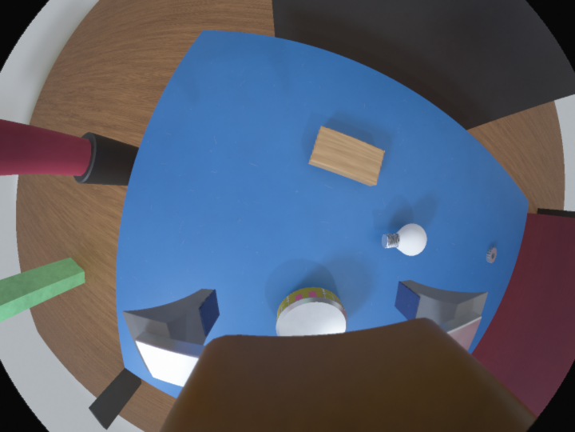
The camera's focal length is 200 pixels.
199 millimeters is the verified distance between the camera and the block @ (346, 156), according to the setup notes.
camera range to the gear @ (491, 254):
220 millimeters
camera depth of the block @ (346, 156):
199 millimeters
